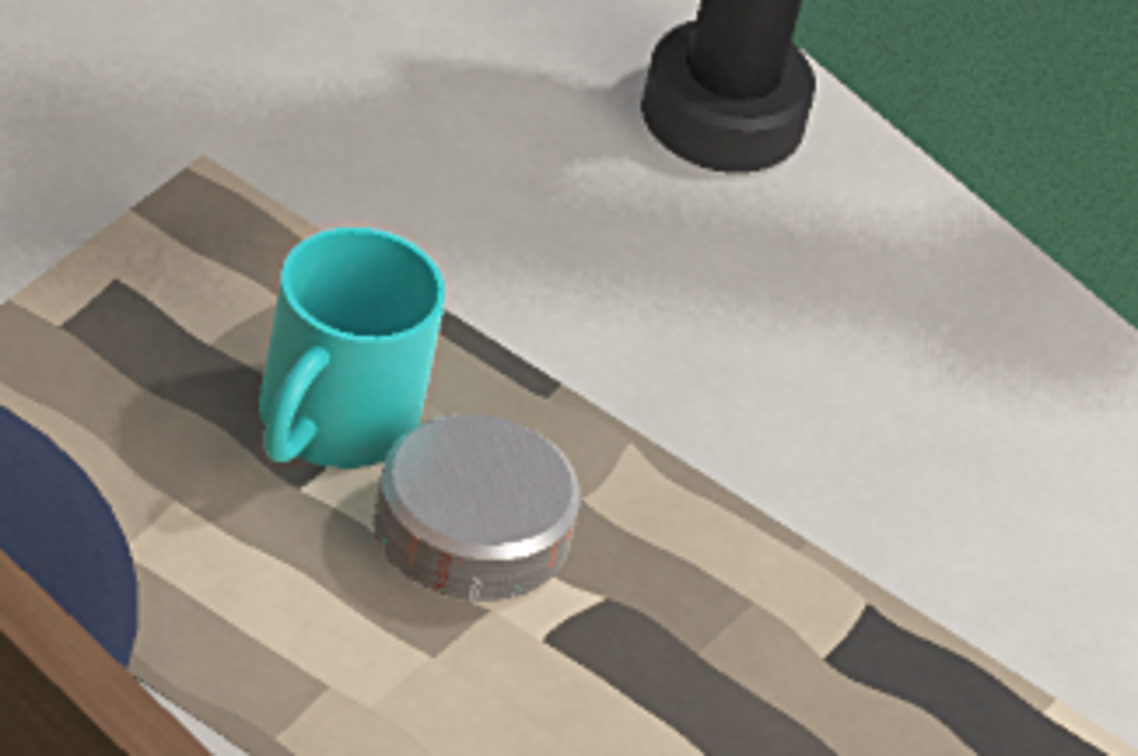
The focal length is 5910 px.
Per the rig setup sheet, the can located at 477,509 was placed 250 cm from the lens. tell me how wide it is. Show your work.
Depth = 250.0 cm (given)
Edges: (378, 488), (574, 527)
Size in pixels = √((574 - 378)² + (527 - 488)²) = 200 px
Physical size = depth × size in pixels / focal length = 250.0 × 200 / 5910 = 8.5 cm
